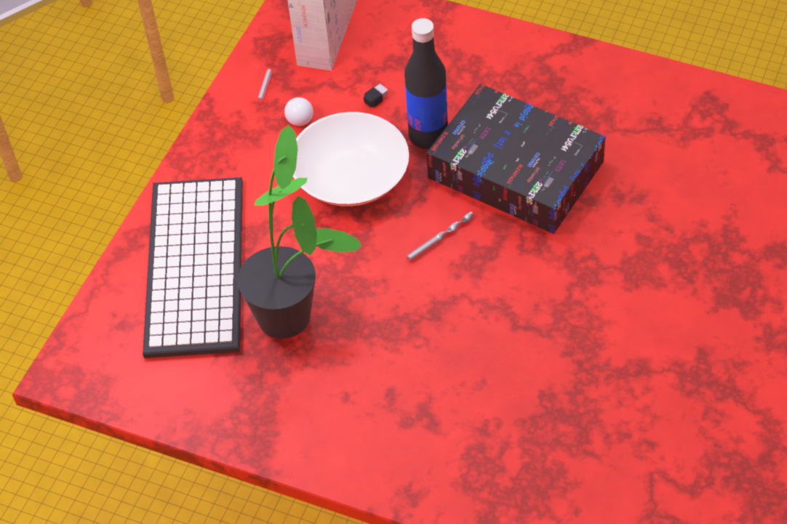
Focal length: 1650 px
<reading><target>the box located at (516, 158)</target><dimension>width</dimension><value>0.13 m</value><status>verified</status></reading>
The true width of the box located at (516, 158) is 0.13 m.
